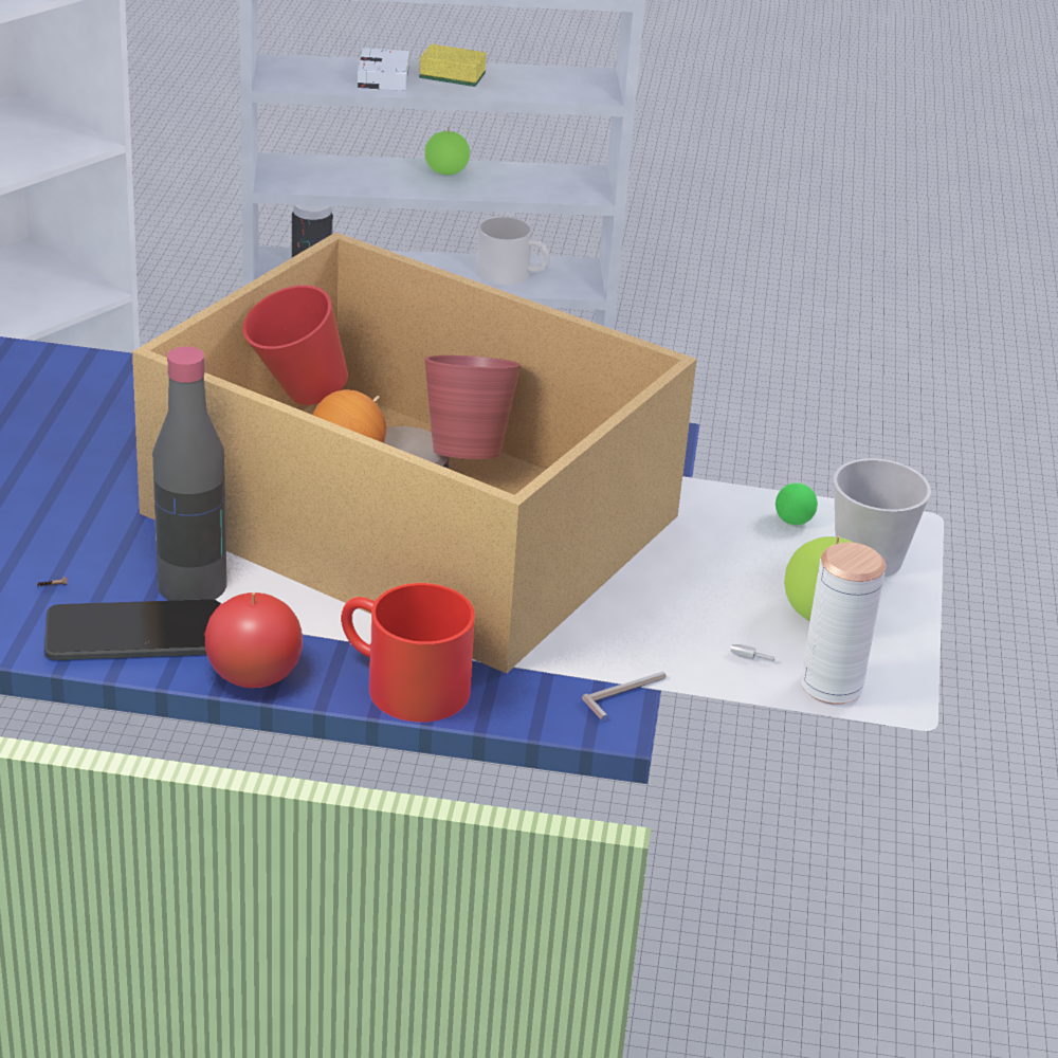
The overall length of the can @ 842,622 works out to 0.14 m.
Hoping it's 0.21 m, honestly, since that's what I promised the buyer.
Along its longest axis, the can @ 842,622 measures 0.14 m.
